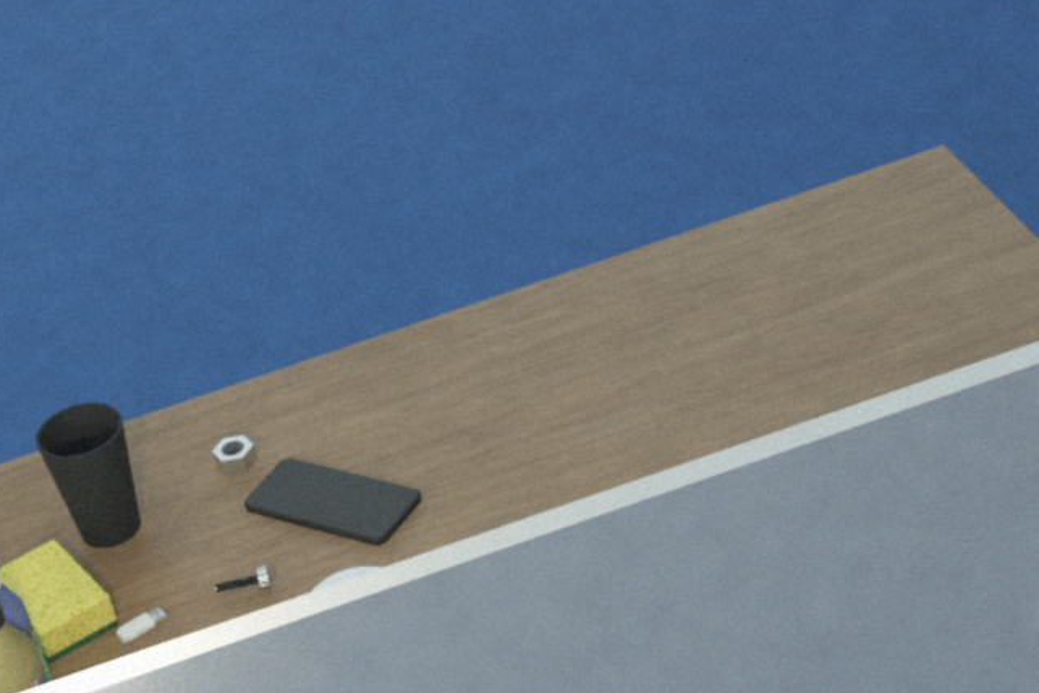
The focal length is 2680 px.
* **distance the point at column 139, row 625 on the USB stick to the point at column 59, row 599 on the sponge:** 0.07m
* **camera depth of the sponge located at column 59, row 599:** 2.2m
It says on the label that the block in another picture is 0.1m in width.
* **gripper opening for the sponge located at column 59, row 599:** 0.06m
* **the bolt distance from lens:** 2.2m
